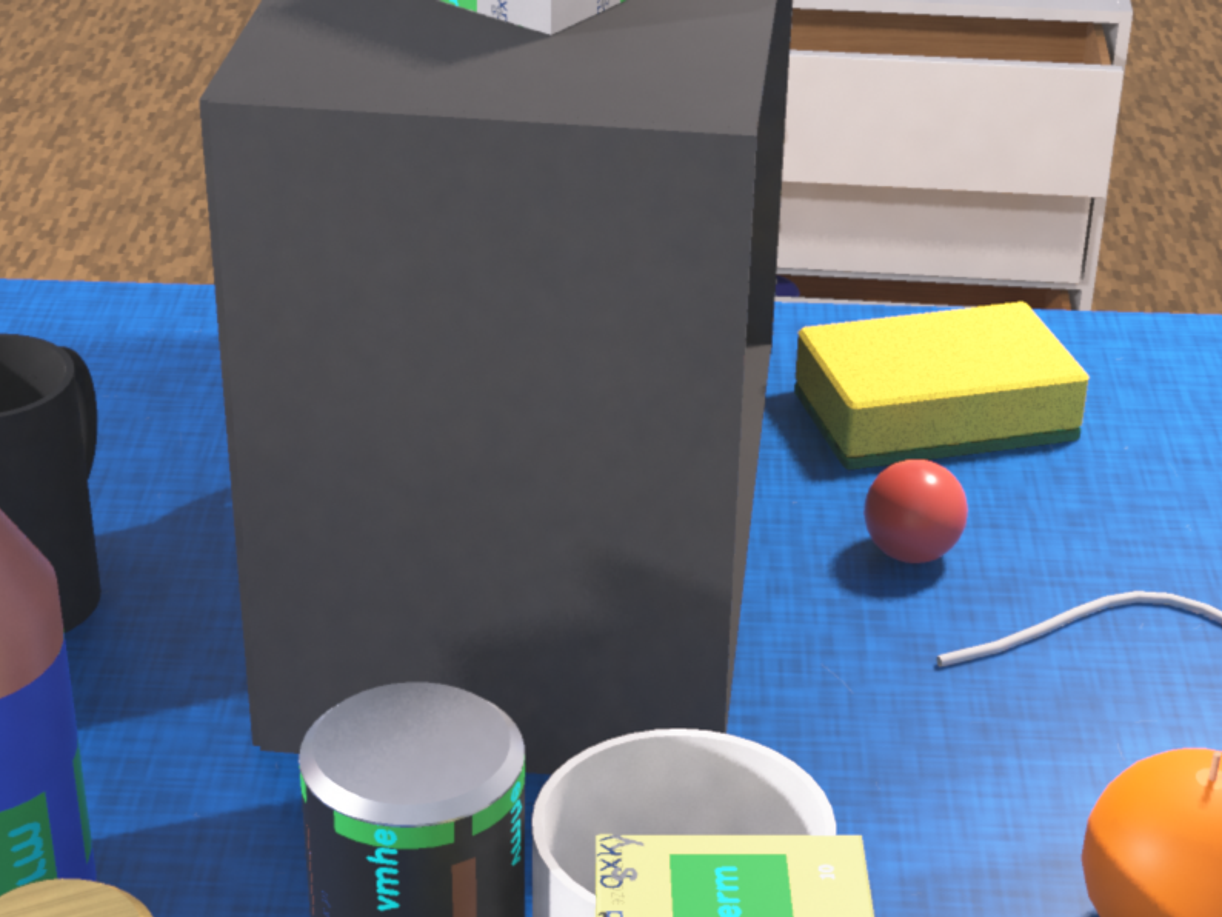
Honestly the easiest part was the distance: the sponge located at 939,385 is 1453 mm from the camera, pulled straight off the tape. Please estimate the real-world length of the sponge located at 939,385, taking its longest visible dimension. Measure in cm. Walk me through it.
Depth = 145.3 cm (as stated)
Opposite edges: (800, 401), (1081, 368)
Apparent span = sqrt((1081 - 800)**2 + (401 - 368)**2) = 283 px
Focal length ~ 2440 px
True span = depth * apparent span / focal length = 145.3 * 283 / 2440 = 16.9 cm
